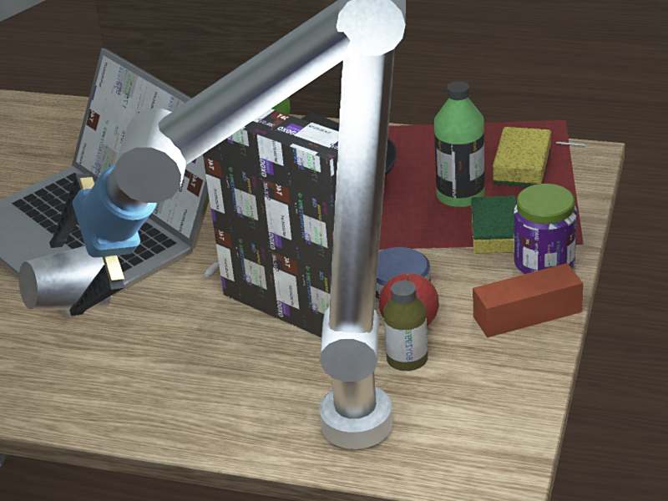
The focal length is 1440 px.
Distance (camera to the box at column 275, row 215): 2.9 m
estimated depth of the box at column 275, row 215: 2.9 m.
